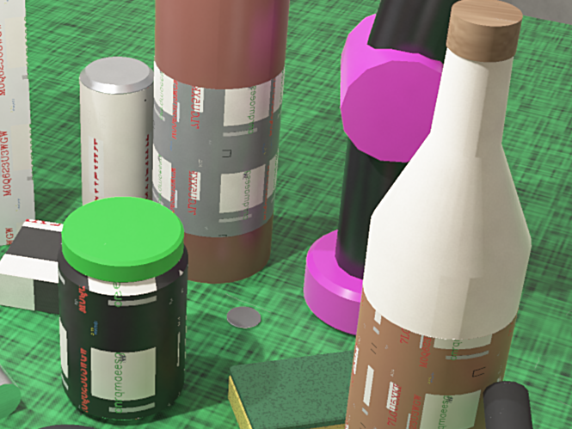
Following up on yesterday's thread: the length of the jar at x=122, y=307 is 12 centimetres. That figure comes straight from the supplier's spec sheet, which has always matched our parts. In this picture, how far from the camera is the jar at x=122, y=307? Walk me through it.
Actual size ≈ 12.0 cm (your figure)
Edge pixels: (123, 197), (123, 419)
Size in the image = 419 − 197 = 222 px
Focal length ≈ 1210 px
Distance from the camera = focal length × actual size / size in the image = 1210 × 12.0 / 222 = 65.4 cm
